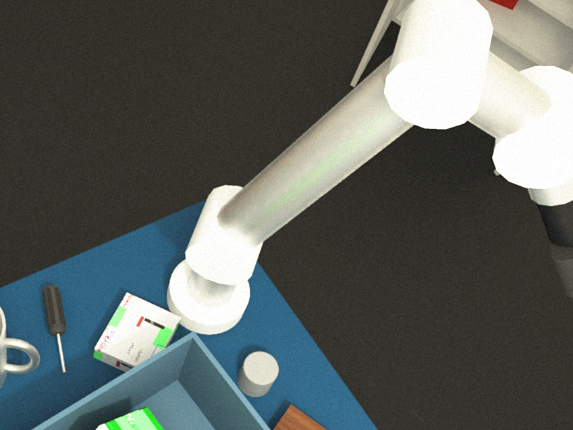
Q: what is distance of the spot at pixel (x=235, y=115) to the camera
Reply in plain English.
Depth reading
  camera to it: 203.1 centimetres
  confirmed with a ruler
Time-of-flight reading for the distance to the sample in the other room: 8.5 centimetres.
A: The depth is 203.1 centimetres.
